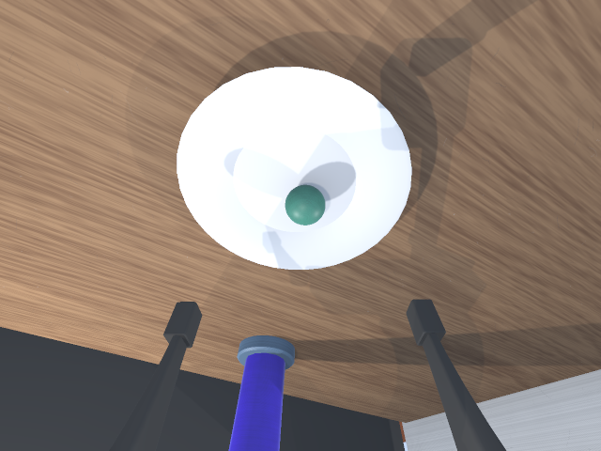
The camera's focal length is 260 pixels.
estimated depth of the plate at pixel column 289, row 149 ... 19.5 centimeters.
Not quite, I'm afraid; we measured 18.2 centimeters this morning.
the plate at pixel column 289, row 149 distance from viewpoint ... 18.2 centimeters.
